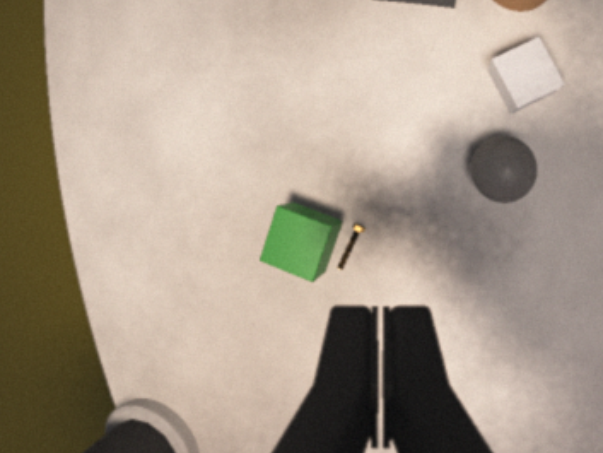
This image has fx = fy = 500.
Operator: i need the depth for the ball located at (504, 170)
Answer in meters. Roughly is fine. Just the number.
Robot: 0.27
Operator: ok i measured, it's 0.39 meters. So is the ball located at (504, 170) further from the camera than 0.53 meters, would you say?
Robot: no
